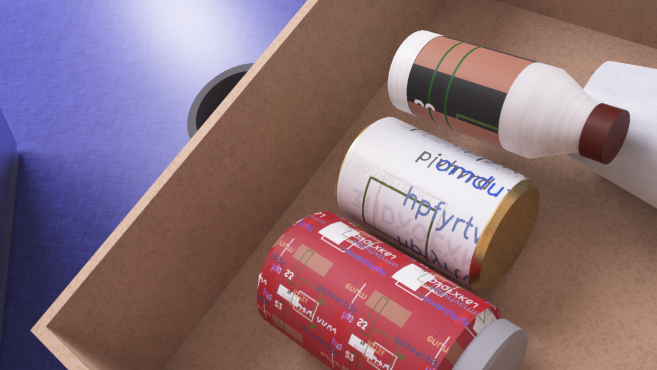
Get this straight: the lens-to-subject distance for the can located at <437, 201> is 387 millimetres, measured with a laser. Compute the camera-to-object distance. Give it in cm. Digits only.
38.7

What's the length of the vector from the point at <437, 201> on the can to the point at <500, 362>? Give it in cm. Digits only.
9.6

